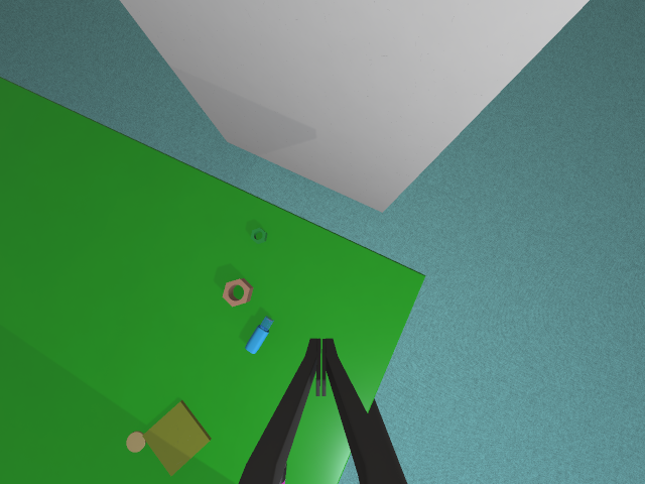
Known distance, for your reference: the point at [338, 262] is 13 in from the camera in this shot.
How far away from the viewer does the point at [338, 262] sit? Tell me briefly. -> The depth of the point at [338, 262] is 13 in.
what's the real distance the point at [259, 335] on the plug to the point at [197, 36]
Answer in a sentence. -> A straight line from the point at [259, 335] on the plug to the point at [197, 36] would be 29.6 in long.
